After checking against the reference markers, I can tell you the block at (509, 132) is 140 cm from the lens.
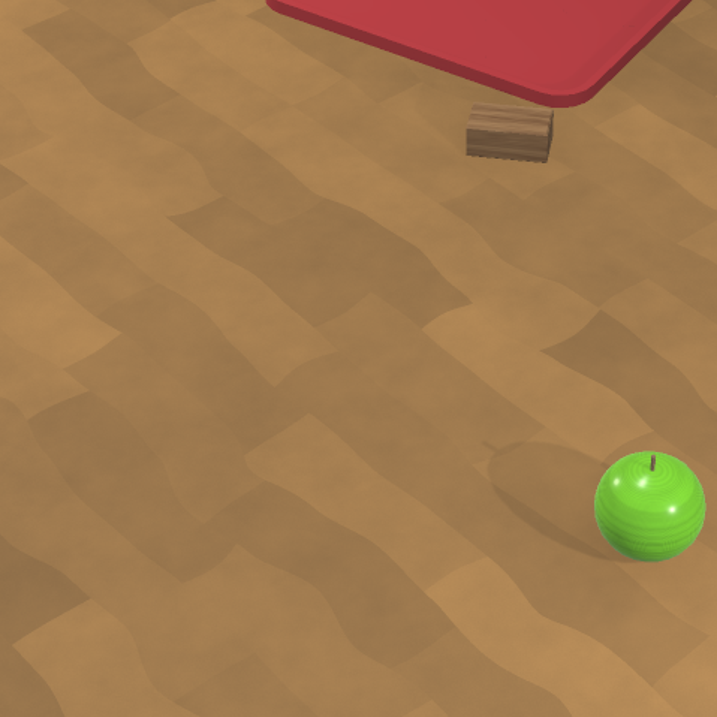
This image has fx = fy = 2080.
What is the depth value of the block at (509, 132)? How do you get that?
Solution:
Distance ~ 140.0 cm (your figure)
No estimate is needed, so the answer is 140.0 cm.
